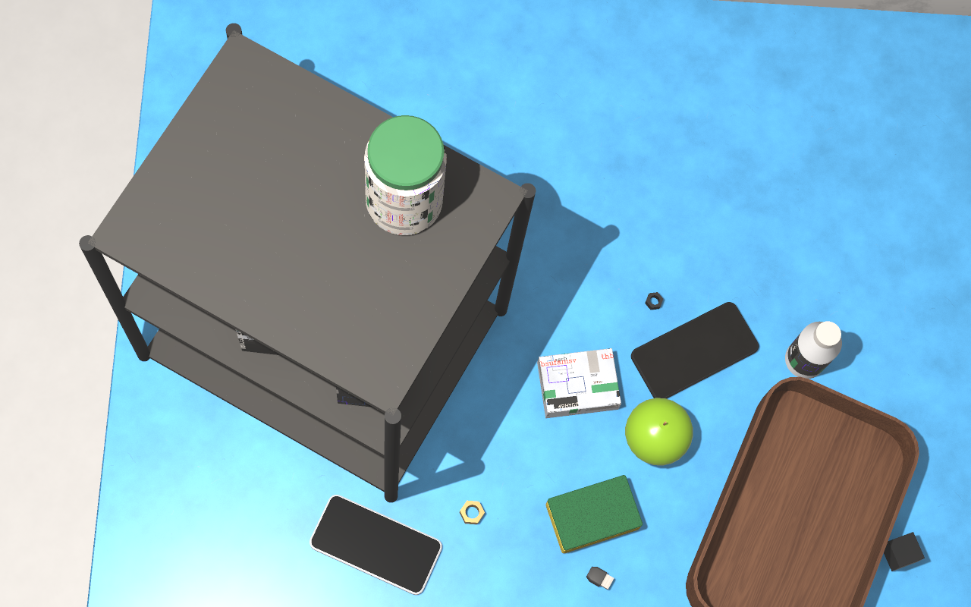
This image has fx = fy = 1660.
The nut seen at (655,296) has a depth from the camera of 2.08 m.
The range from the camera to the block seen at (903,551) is 1.97 m.
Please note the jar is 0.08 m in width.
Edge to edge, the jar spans 0.08 m.
